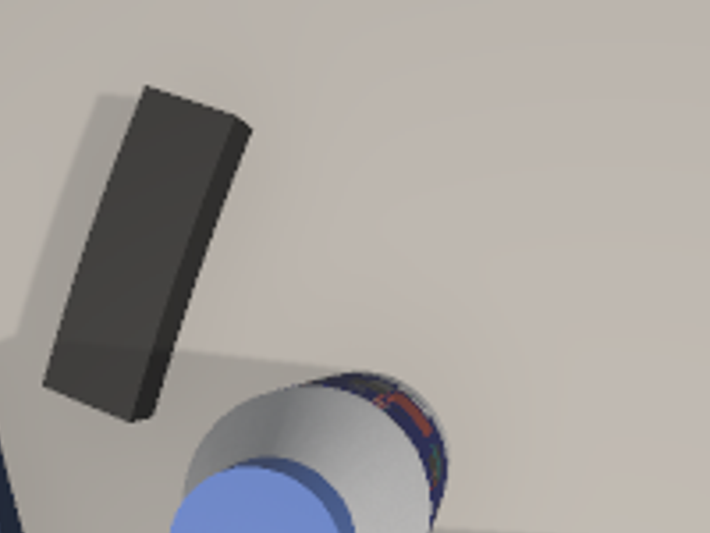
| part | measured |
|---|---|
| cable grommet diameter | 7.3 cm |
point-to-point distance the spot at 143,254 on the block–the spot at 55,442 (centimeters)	6.8
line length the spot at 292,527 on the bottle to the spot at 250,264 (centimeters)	13.7
